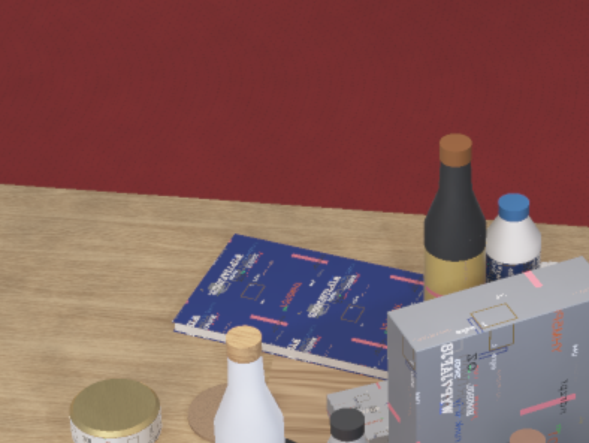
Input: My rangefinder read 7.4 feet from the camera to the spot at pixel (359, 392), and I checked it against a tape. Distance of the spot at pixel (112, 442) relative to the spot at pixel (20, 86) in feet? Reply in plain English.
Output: As the crow flies, the spot at pixel (20, 86) to the spot at pixel (112, 442) is 7.7 feet.
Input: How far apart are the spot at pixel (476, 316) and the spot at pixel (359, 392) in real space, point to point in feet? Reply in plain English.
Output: From the spot at pixel (476, 316) to the spot at pixel (359, 392) it is 1.1 feet.
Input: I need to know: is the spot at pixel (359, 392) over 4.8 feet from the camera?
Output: Yes
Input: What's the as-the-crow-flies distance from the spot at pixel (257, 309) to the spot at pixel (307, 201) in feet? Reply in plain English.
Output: A string stretched from the spot at pixel (257, 309) to the spot at pixel (307, 201) would measure 5.8 feet.
